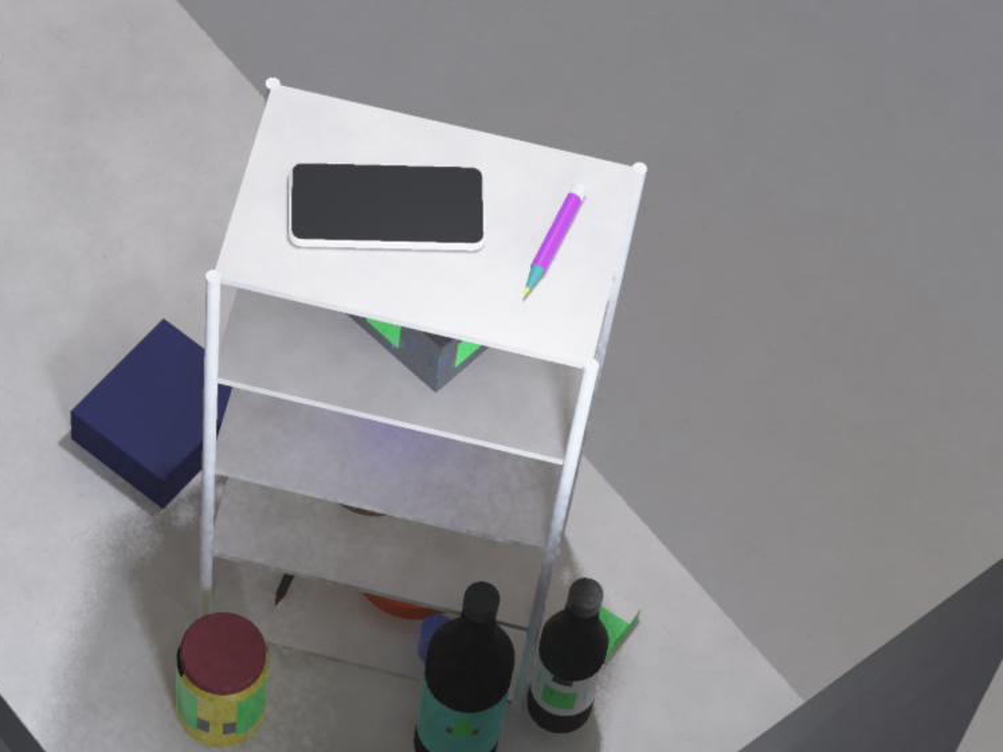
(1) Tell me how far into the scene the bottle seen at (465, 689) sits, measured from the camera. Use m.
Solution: around 3 metres
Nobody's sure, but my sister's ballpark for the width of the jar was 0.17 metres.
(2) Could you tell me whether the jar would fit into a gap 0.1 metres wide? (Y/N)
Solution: Y
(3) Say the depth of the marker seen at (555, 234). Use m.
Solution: around 2.69 metres
